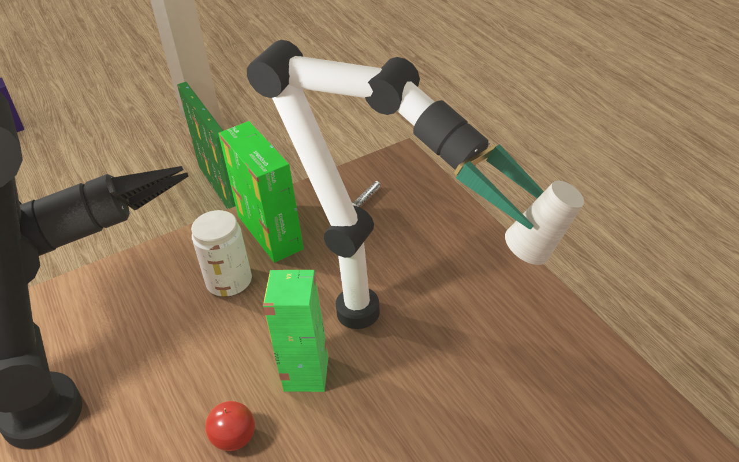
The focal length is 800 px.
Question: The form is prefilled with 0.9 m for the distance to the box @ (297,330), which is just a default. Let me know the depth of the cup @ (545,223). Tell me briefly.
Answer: 1.027 m.

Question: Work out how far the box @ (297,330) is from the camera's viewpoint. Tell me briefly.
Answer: I'd say 1.189 m.

